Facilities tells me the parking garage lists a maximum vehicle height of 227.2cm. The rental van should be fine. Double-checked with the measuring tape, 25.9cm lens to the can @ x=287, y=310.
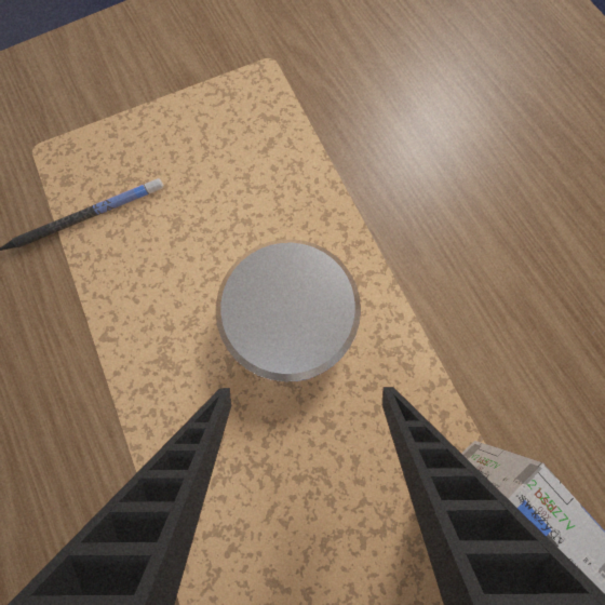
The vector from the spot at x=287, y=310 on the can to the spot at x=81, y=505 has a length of 22.3cm.
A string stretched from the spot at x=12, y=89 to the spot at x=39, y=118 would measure 4.9cm.
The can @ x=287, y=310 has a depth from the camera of 25.9cm.
